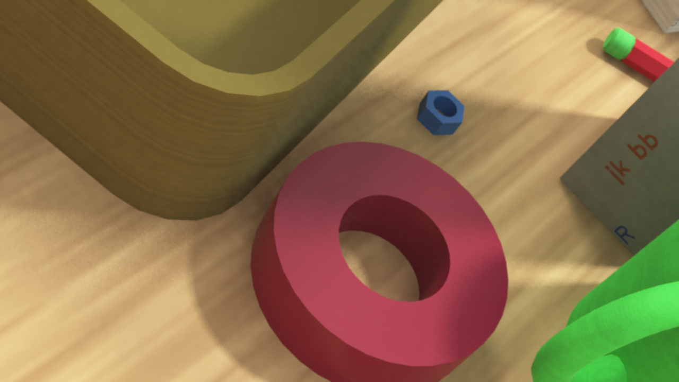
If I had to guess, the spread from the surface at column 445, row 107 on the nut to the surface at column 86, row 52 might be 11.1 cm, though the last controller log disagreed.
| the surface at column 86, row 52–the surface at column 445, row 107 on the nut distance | 12.9 cm |
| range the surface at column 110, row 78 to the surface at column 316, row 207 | 6.2 cm |
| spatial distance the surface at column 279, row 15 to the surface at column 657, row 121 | 12 cm |
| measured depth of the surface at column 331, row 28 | 24.4 cm |
